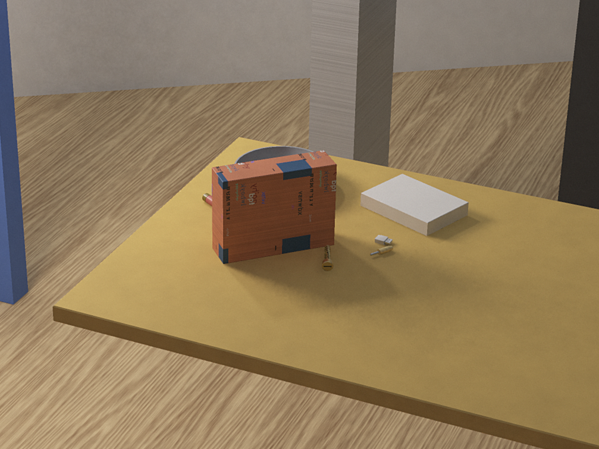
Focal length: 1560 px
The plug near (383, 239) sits 2.68 m from the camera.
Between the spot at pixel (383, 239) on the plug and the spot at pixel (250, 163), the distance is 0.27 m.
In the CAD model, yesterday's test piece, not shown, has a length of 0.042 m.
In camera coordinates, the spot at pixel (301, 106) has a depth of 5.38 m.
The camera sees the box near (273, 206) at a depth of 2.6 m.
